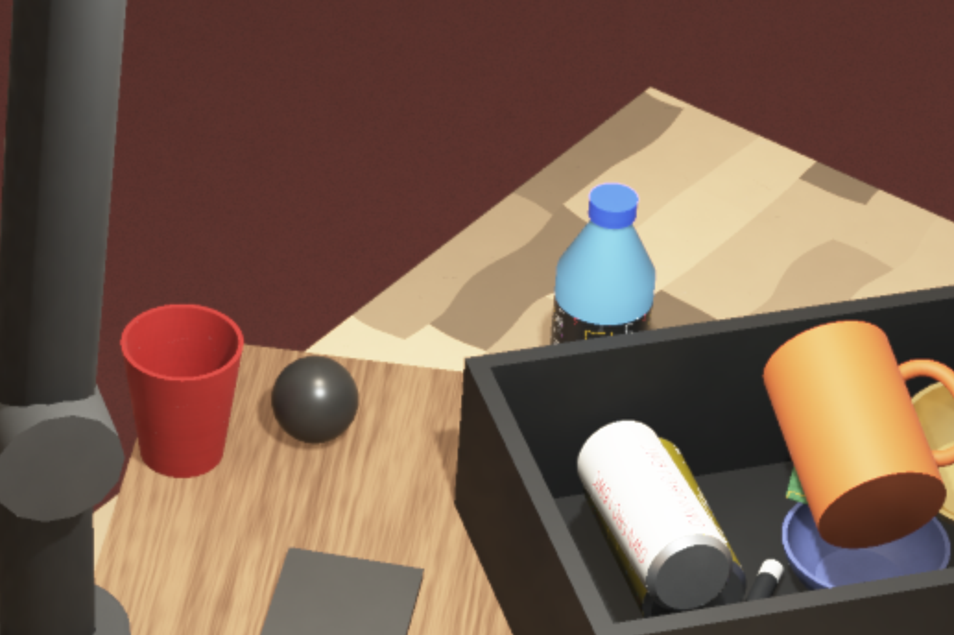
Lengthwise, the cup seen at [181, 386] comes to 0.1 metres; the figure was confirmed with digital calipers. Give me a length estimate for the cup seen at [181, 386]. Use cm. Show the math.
Physical span ≈ 10.0 cm (your figure)
So the length is 10.0 cm.
